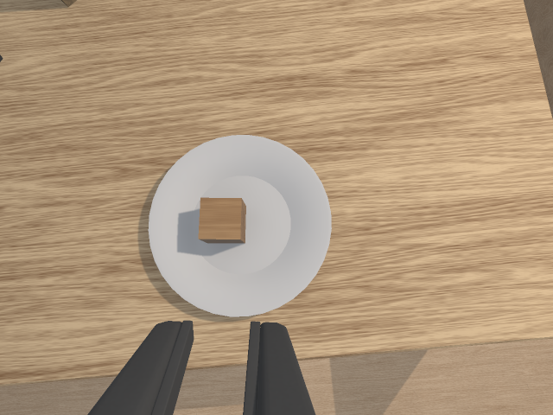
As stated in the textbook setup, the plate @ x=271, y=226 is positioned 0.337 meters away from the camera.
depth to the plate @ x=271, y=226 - 0.337 meters
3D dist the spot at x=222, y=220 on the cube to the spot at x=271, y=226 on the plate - 0.052 meters
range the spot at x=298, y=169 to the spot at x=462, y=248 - 0.162 meters
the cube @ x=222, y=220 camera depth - 0.304 meters
